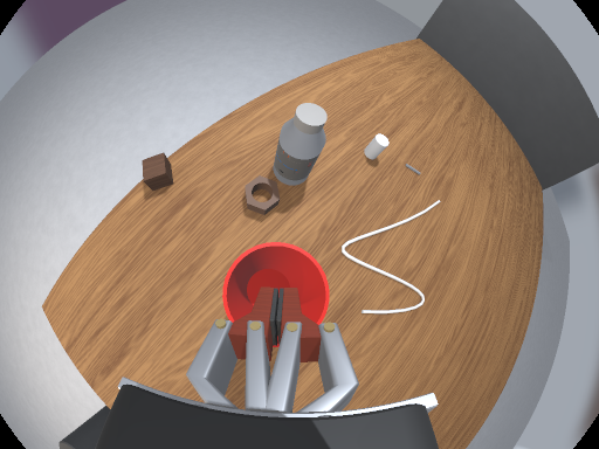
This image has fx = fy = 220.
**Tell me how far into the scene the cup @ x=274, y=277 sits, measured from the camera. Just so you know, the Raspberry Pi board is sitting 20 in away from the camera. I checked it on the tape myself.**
Approx. 9.7 in

